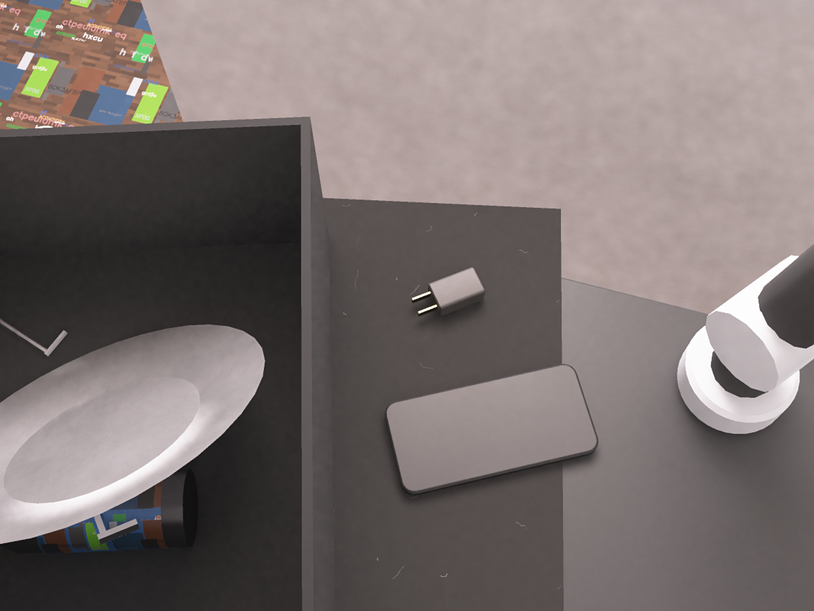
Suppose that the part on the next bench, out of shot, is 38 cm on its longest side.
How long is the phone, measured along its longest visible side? Probably 15.2 cm.
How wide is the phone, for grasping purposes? 7.3 cm or so.
